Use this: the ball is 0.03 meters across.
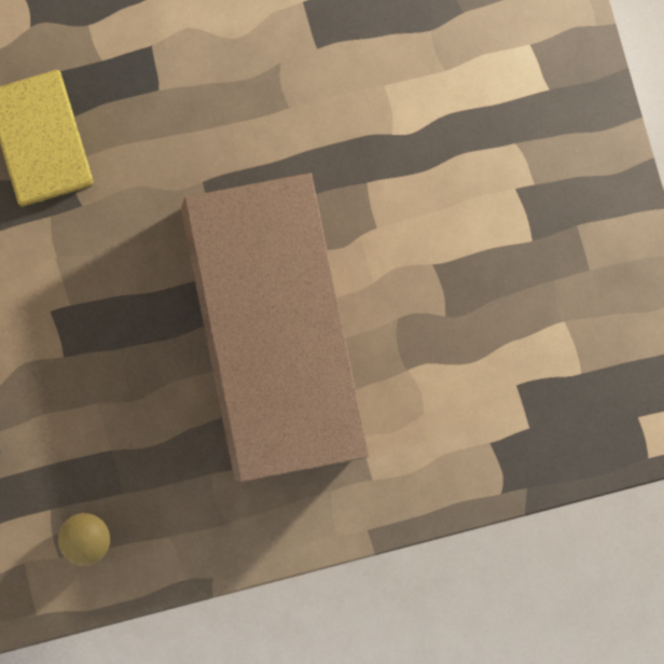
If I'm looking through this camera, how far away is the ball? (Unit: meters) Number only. 1.18
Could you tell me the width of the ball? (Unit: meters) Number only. 0.03
